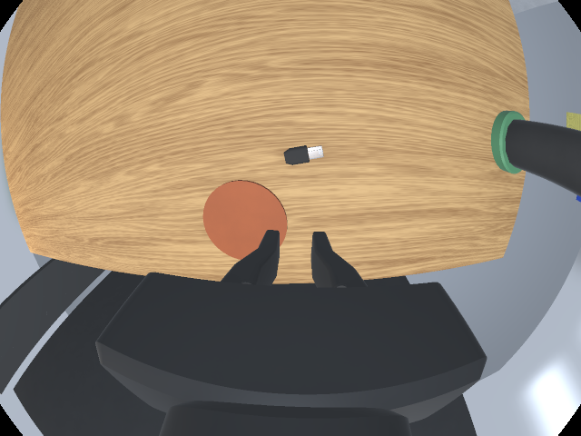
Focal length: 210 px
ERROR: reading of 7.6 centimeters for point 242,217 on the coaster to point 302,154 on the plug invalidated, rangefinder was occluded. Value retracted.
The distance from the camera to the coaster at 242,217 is 24.7 centimeters.
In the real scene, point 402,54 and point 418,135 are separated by 9.6 centimeters, point to point.
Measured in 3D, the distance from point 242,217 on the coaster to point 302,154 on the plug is 10 centimeters.
